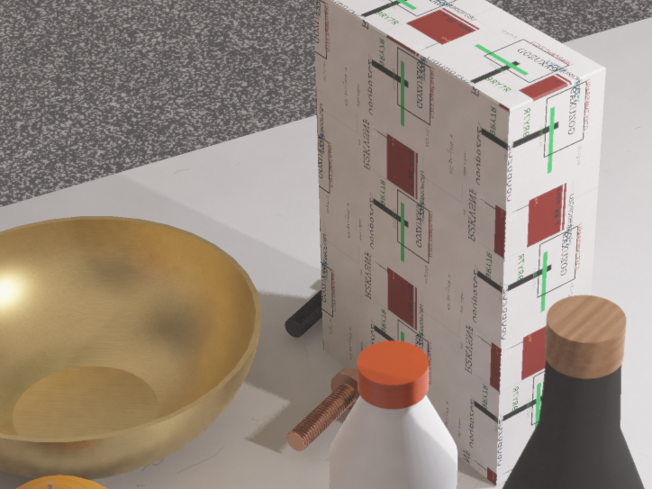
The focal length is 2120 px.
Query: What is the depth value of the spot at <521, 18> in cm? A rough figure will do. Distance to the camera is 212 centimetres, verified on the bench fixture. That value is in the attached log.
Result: 212 centimetres
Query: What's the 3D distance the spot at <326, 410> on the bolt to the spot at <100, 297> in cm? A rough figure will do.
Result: approx. 12 centimetres
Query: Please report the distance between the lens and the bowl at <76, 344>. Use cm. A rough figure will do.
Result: approx. 87 centimetres
